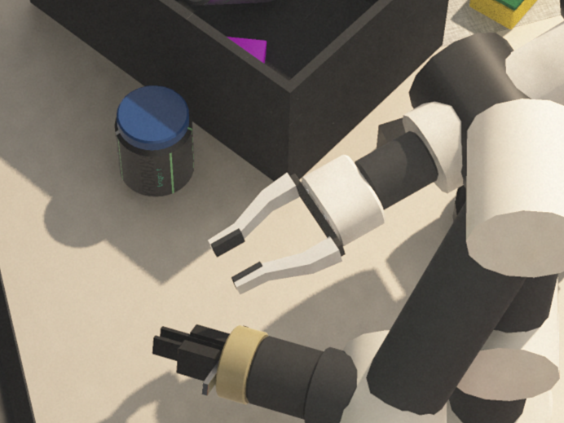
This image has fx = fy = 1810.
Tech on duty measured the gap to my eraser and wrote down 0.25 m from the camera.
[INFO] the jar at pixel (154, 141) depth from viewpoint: 1.8 m
